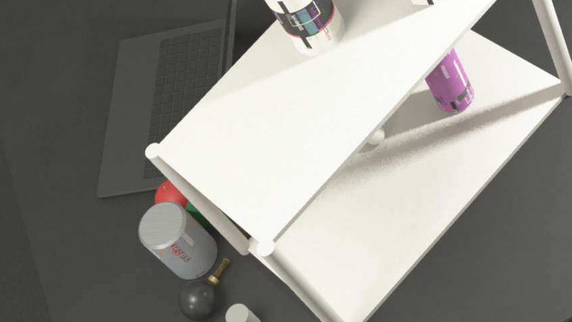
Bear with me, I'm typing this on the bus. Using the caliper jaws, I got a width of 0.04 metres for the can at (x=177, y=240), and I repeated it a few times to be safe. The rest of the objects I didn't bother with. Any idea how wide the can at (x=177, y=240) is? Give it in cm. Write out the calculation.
True size = 4.0 cm (as stated)
No estimate is needed, so the answer is 4.0 cm.
